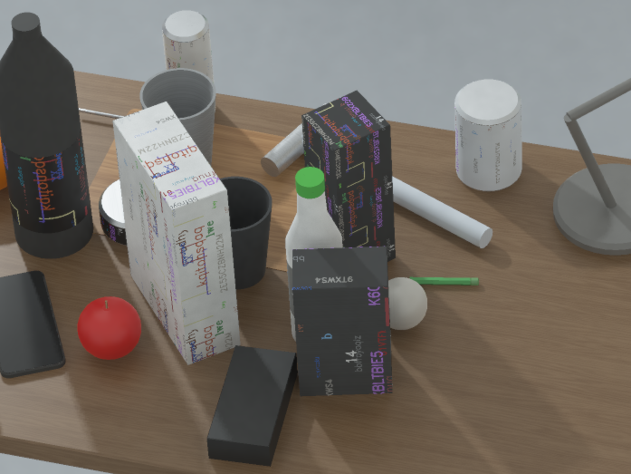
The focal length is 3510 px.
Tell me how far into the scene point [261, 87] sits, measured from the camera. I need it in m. 5.31 m
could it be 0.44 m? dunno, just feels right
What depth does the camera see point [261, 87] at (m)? 5.31 m
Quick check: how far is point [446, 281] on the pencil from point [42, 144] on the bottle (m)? 0.46 m
